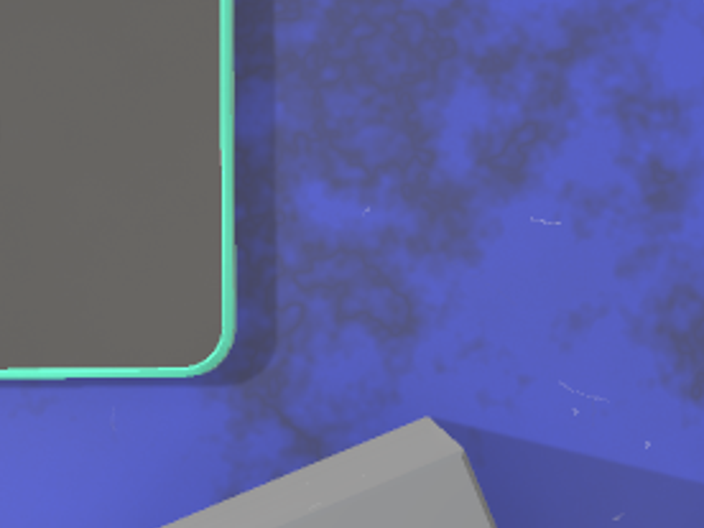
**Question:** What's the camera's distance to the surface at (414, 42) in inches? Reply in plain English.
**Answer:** The range from the camera to the surface at (414, 42) is 8.8in.

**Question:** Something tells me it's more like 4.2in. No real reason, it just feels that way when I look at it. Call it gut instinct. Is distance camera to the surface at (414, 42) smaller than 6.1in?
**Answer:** no

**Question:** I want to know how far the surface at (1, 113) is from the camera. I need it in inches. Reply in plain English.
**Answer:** The depth of the surface at (1, 113) is 8.4in.

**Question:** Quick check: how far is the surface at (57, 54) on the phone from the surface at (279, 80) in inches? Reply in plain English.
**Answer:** Between the surface at (57, 54) on the phone and the surface at (279, 80), the distance is 1.8in.

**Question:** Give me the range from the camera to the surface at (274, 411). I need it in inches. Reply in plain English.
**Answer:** Measured from the camera, the surface at (274, 411) is 8.5in away.

